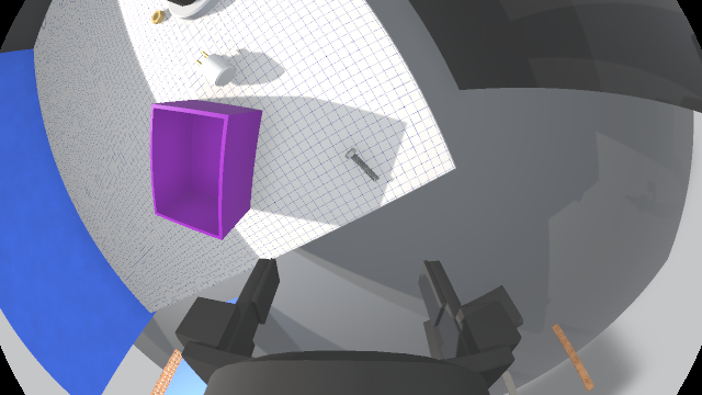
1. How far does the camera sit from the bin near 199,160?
27.1 centimetres
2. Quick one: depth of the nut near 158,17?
18.1 centimetres
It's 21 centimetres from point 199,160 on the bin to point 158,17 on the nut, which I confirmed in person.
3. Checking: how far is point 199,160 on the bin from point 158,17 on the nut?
21 centimetres
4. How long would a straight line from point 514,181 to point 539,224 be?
33.4 centimetres
